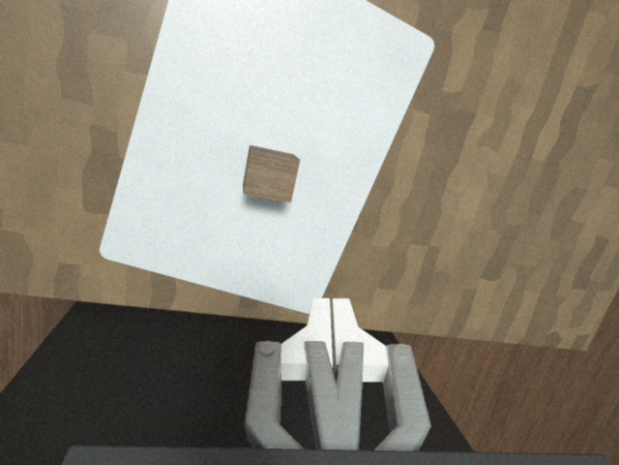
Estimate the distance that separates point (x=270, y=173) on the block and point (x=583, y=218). approx. 42.6cm
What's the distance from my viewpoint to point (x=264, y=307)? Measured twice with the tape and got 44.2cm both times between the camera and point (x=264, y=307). 44.2cm
